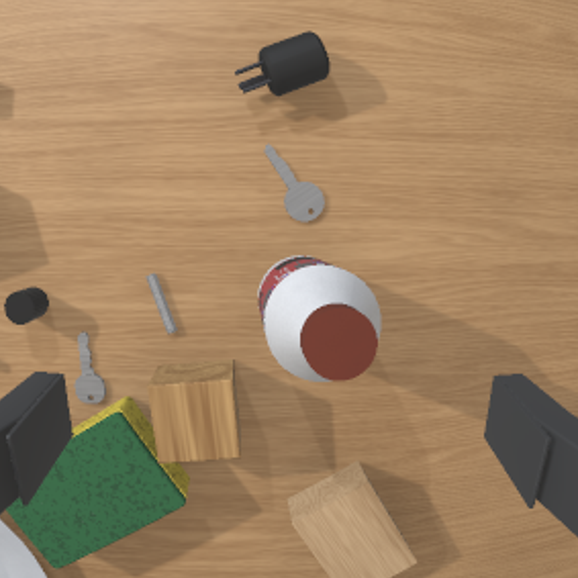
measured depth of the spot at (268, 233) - 14 inches.
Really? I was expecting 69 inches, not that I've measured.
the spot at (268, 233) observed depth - 14 inches.
